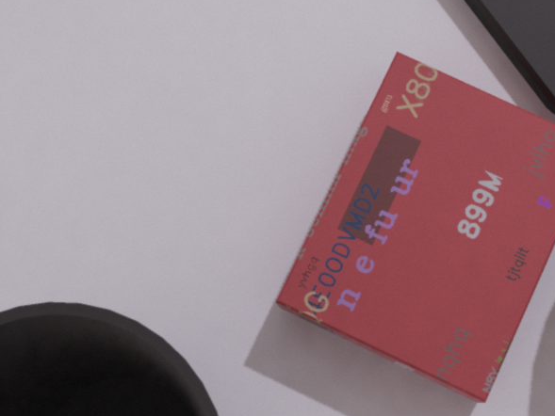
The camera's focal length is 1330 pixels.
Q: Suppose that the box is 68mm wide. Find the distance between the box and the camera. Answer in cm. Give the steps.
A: Physical size ~ 6.8 cm, as given
Endpoints: (334, 180), (541, 274)
Apparent size = sqrt((541 - 334)**2 + (274 - 180)**2) = 227 px
Depth = focal length * physical size / apparent size = 1330 * 6.8 / 227 = 39.8 cm
